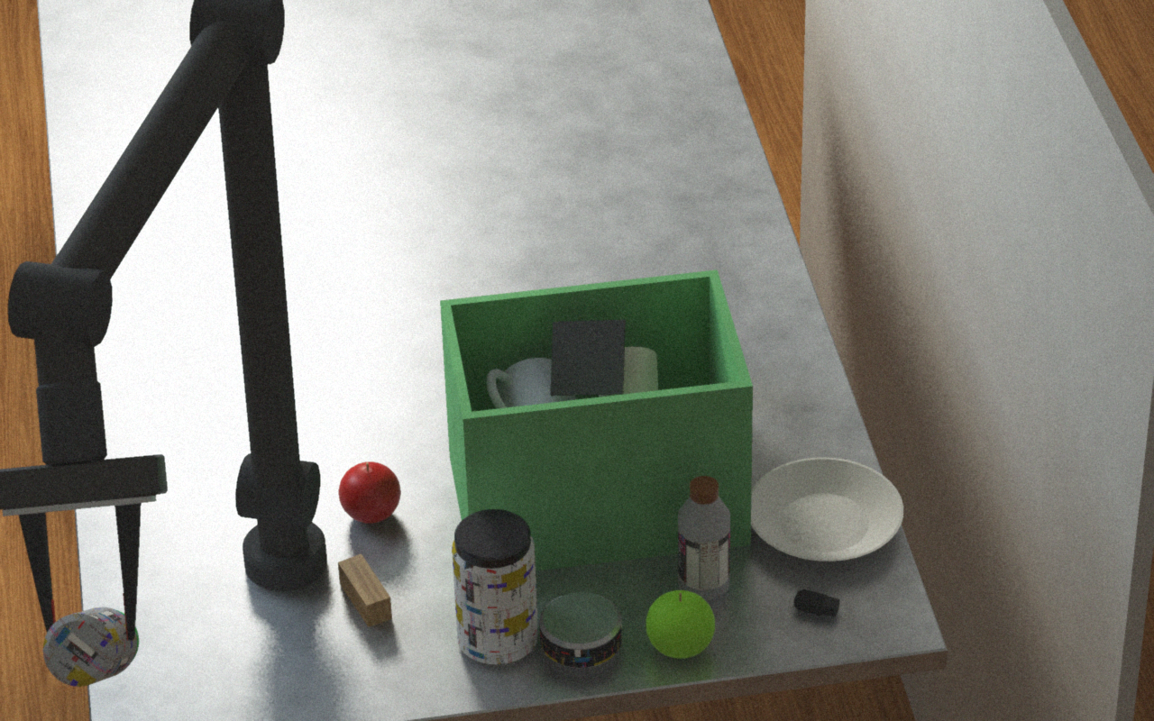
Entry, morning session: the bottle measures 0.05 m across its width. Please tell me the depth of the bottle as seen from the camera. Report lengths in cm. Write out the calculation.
True span = 5.0 cm (given)
Endpoints: (678, 538), (729, 538)
Span in pixels = 729 − 678 = 51 px
Focal length ≈ 3310 px
Distance = focal length × true span / span in pixels = 3310 × 5.0 / 51 = 324.5 cm
